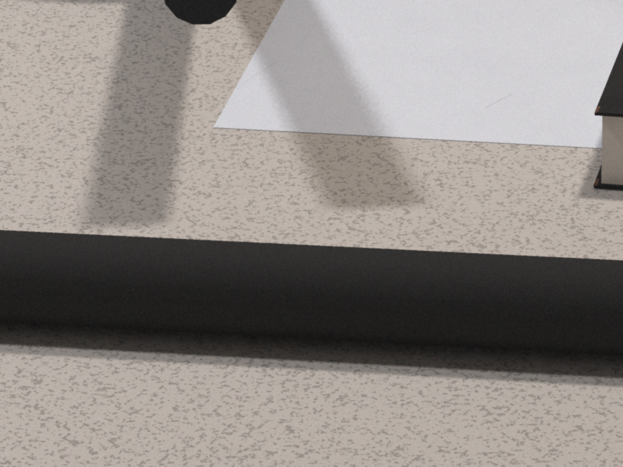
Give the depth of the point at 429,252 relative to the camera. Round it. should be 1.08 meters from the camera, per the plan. 0.83 meters.
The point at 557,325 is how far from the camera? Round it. 0.82 meters.
